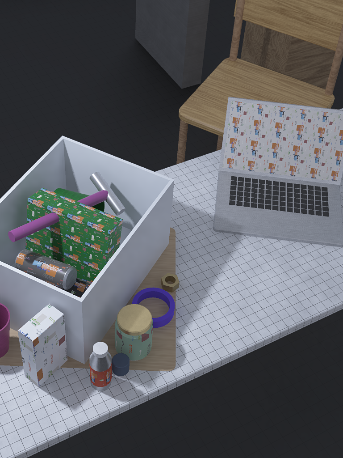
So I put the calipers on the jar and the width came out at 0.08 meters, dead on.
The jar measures 0.08 meters across.
